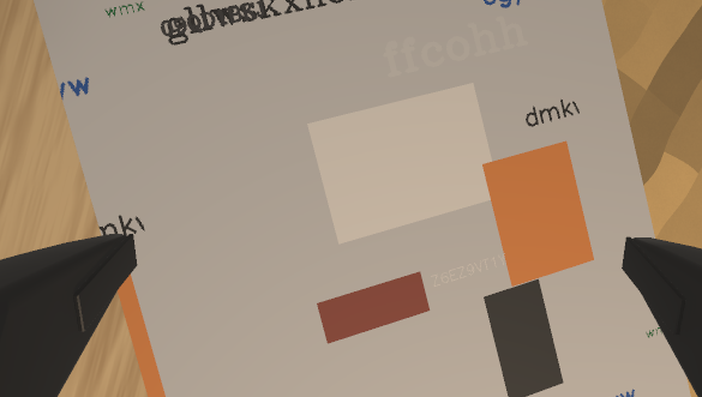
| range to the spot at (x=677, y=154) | 267 millimeters |
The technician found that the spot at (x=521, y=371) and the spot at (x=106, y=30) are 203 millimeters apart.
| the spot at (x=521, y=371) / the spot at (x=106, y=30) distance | 203 millimeters |
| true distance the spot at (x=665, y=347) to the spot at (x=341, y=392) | 140 millimeters |
